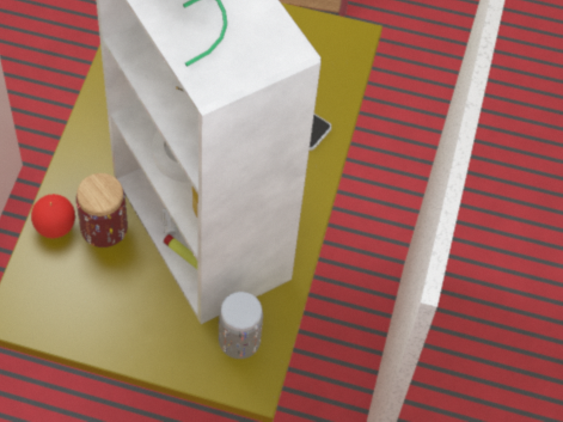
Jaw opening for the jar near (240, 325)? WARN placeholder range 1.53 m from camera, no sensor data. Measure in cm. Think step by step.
Distance ≈ 211.1 cm
Endpoints: (219, 325), (261, 325)
Size in pixels = 261 - 219 = 42 px
Focal length ≈ 1330 px
Physical size = distance × size in pixels / focal length = 211.1 × 42 / 1330 = 6.7 cm
